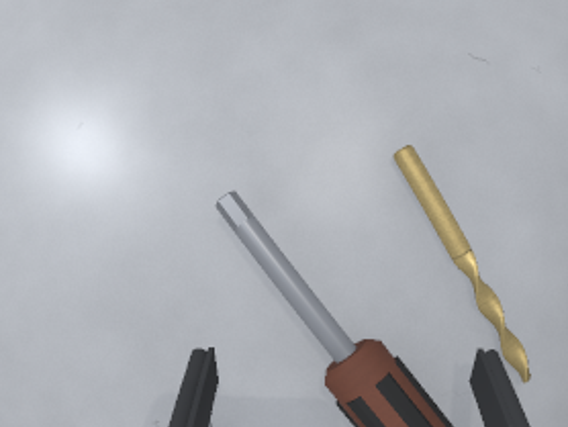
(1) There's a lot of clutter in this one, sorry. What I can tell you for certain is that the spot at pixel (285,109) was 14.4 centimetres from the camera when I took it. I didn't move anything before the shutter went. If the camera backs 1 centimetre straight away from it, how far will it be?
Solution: 15.4 centimetres.
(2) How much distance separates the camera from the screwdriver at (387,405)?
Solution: 11.3 centimetres.
